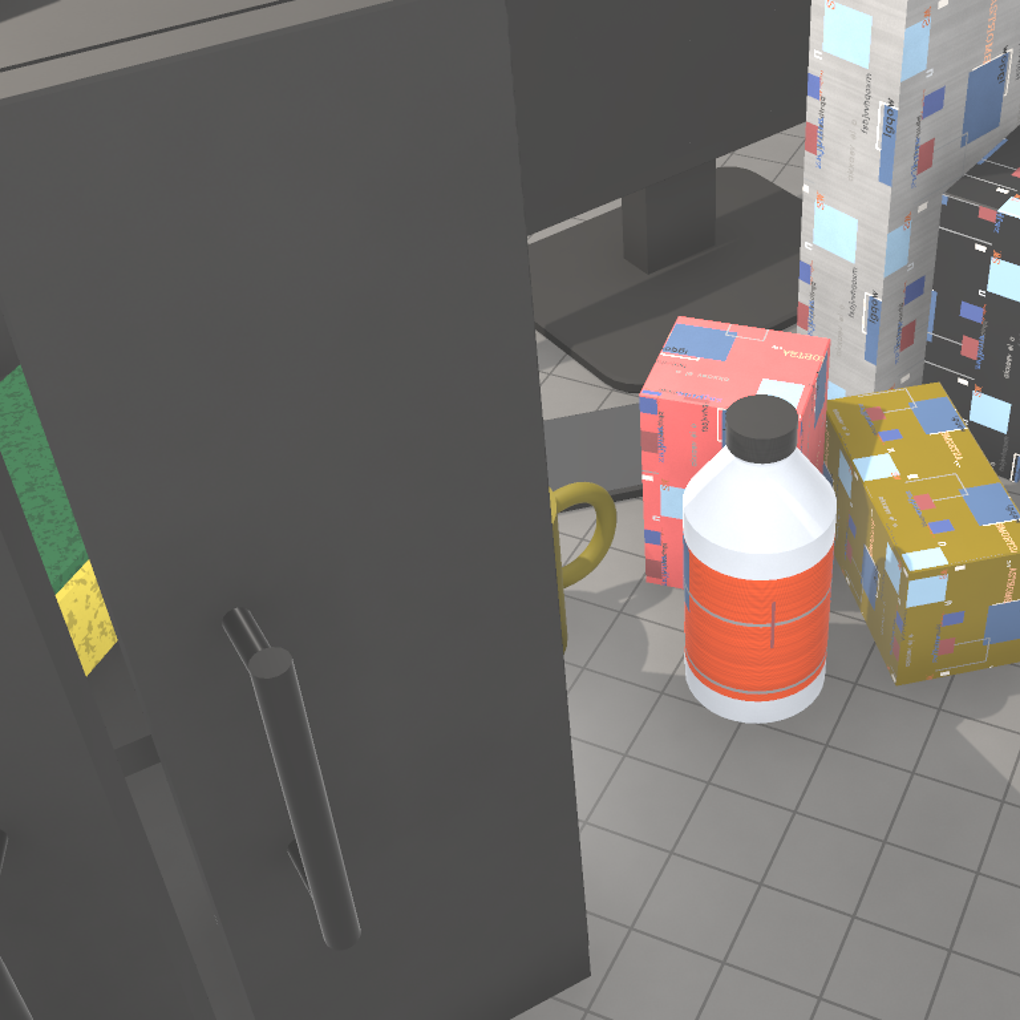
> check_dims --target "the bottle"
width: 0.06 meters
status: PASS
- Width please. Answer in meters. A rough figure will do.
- 0.06 meters
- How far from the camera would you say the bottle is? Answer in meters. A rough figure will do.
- 0.62 meters
